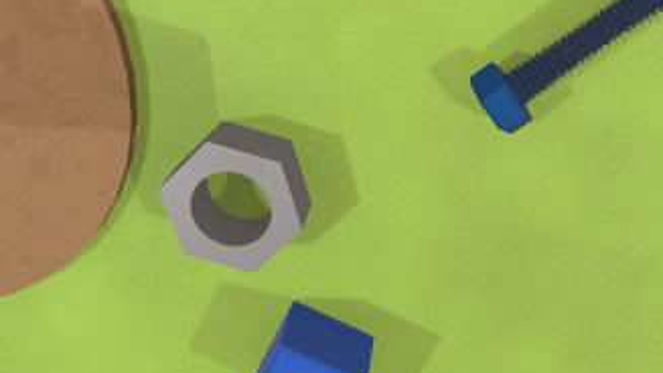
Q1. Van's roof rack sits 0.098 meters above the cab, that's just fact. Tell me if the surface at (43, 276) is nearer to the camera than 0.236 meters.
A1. yes

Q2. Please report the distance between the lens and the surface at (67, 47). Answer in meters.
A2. 0.181 meters

